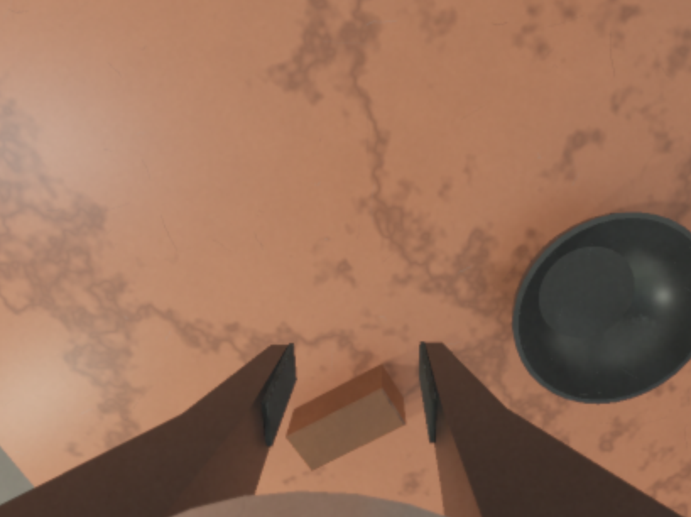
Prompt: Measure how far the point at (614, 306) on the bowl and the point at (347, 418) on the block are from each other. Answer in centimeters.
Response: 17.7

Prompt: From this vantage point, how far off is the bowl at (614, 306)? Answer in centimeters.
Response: 26

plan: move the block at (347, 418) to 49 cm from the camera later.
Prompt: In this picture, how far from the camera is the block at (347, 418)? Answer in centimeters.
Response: 26.1

